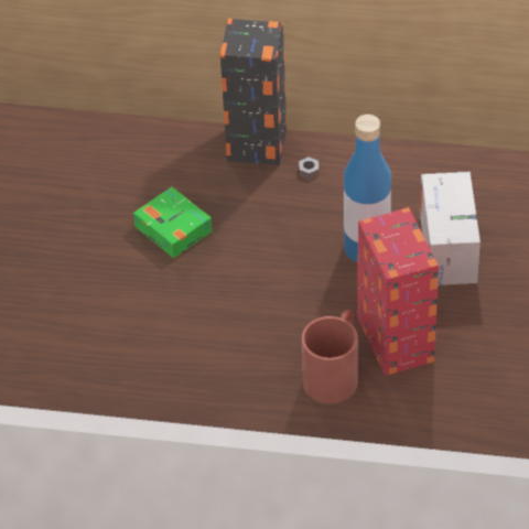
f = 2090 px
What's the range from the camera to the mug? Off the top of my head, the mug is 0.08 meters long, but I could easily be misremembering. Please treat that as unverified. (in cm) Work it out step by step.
Actual span ≈ 10.6 cm
Edges: (330, 316), (330, 402)
Span in the image = 402 - 316 = 86 px
Depth = focal length · actual span / span in the image = 2090 · 10.6 / 86 = 257.6 cm
